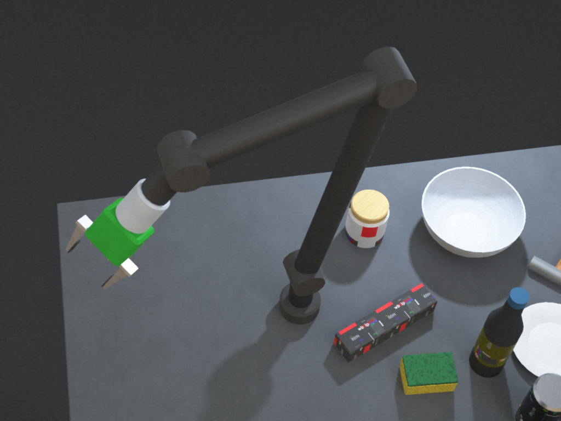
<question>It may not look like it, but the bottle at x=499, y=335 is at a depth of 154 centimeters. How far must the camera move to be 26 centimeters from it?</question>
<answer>128 centimeters</answer>
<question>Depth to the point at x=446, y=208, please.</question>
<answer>roughly 184 centimeters</answer>
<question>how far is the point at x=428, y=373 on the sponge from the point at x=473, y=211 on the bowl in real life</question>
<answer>roughly 38 centimeters</answer>
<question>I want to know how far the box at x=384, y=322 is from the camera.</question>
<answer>roughly 167 centimeters</answer>
